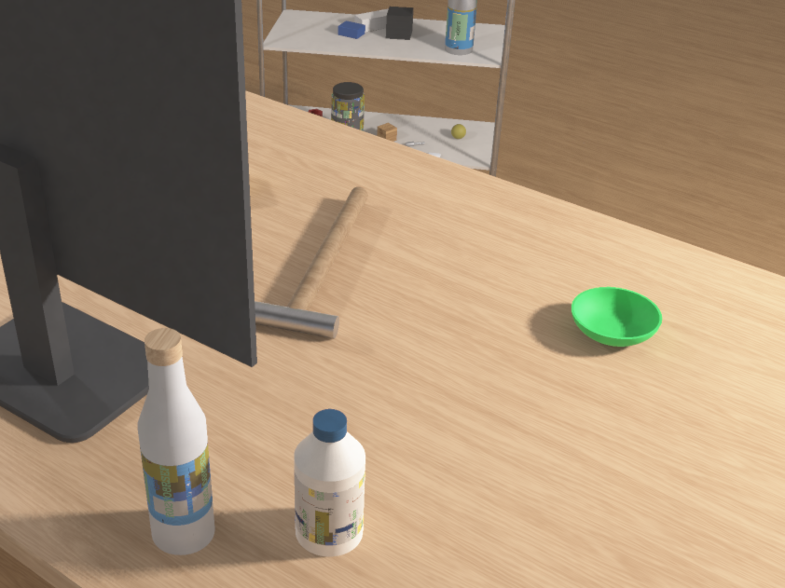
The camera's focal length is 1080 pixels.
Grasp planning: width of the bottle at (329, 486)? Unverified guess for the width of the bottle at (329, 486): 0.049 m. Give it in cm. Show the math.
Depth ≈ 96.6 cm
Endpoints: (295, 482), (364, 482)
Apparent size = 364 - 295 = 69 px
True size = depth · apparent size / focal length = 96.6 · 69 / 1080 = 6.2 cm
